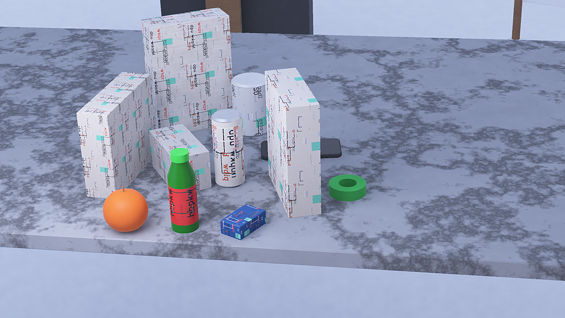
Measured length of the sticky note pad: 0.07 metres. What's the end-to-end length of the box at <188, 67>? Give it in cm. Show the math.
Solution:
Distance from the camera ≈ 204.9 cm
Opposite edges: (184, 13), (195, 130)
Apparent span = √((195 − 184)² + (130 − 13)²) = 118 px
Focal length ≈ 1050 px
Actual span = distance from the camera × apparent span / focal length = 204.9 × 118 / 1050 = 23.0 cm
